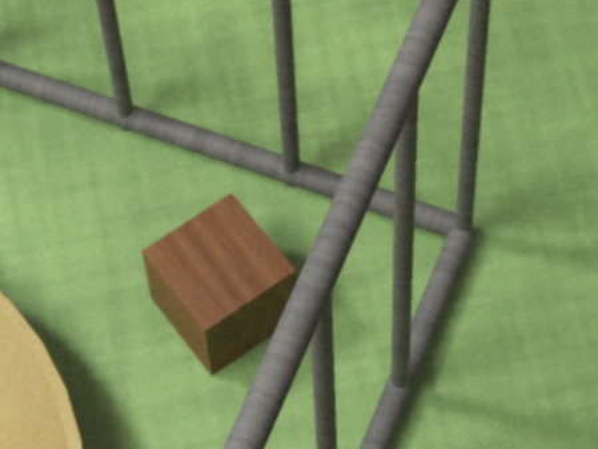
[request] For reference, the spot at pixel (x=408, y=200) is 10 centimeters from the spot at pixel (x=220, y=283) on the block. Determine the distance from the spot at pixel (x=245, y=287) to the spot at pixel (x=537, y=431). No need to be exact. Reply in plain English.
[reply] Straight-line distance, the spot at pixel (x=245, y=287) to the spot at pixel (x=537, y=431): 9 centimeters.
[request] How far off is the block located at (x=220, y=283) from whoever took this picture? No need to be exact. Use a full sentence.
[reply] Along the camera's viewing axis, the block located at (x=220, y=283) is 61 centimeters out.
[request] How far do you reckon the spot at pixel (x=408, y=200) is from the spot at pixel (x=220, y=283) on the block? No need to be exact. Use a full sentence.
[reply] A straight line from the spot at pixel (x=220, y=283) on the block to the spot at pixel (x=408, y=200) would be 10 centimeters long.
